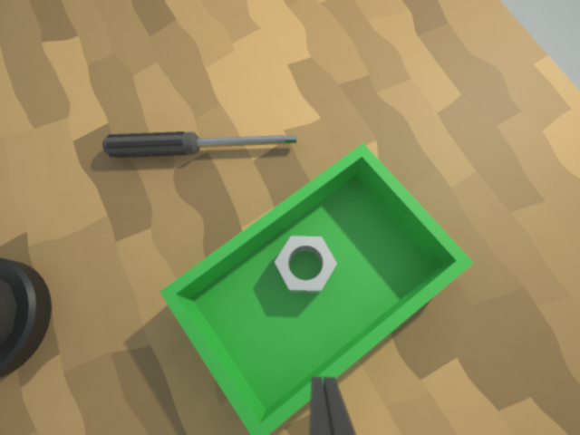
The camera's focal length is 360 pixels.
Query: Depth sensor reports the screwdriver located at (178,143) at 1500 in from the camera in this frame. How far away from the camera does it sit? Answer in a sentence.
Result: It looks closer to 11.6 in, so I'd double-check that 1500 in.
